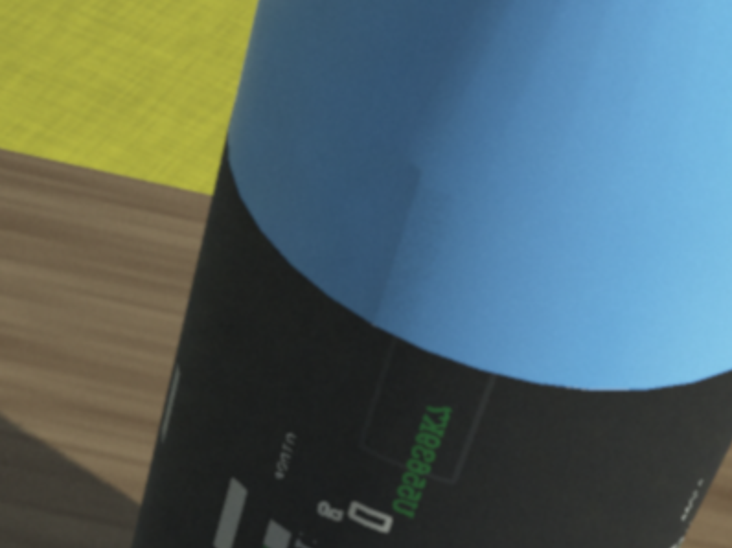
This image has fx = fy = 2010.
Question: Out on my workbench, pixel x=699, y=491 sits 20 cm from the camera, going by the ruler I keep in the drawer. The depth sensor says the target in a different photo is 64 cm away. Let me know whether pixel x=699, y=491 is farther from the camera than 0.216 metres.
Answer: No.

